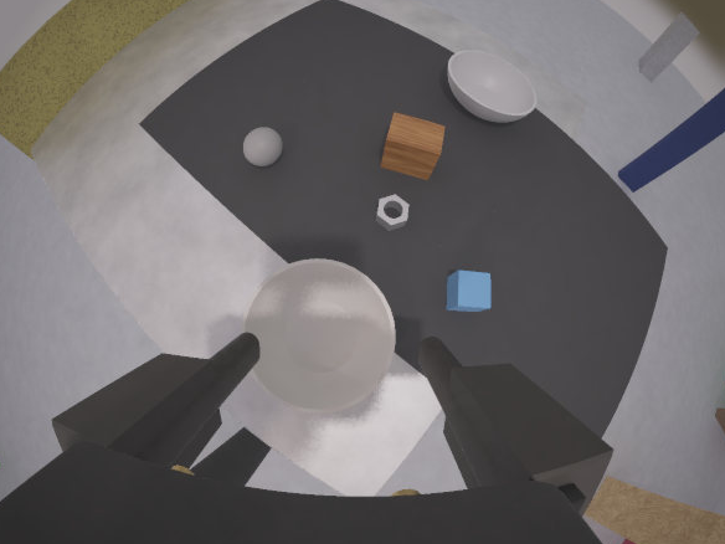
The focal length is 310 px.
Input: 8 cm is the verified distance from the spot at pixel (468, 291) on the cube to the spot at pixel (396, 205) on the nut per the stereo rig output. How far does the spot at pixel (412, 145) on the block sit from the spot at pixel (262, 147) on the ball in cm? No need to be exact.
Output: I get 11 cm.
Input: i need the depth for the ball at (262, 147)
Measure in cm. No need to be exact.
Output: That's 20 cm.
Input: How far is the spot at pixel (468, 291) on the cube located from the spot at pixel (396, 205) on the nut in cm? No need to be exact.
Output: Straight line: 8 cm.
